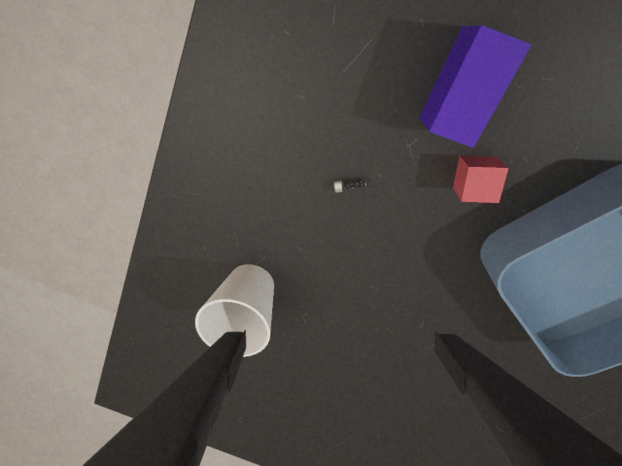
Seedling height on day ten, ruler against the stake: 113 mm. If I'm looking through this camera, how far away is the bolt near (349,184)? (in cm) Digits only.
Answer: 37.8
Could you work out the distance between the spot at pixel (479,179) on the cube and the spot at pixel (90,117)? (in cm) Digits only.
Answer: 139.4
